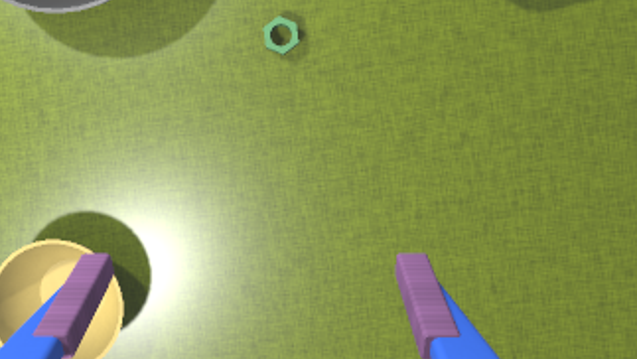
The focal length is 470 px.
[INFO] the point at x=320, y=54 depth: 0.368 m
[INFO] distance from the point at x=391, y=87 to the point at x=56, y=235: 0.299 m
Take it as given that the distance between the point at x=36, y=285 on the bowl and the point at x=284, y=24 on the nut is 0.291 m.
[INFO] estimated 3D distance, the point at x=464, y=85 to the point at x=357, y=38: 0.093 m
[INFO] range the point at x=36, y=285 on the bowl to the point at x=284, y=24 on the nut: 0.291 m
